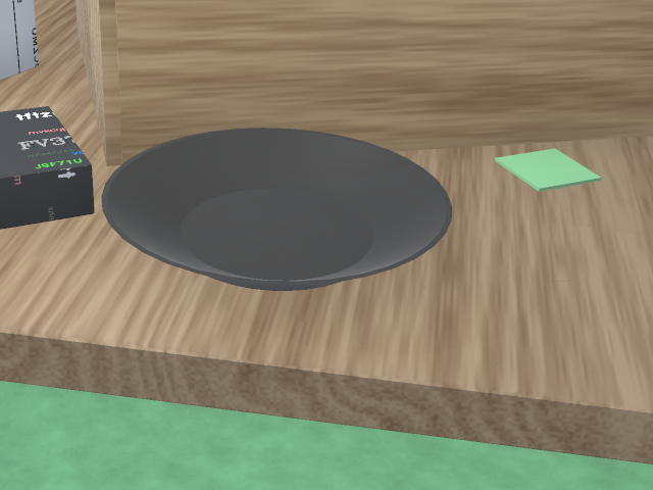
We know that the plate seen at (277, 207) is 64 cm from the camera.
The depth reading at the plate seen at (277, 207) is 64 cm.
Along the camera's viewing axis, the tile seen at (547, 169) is 72 cm out.
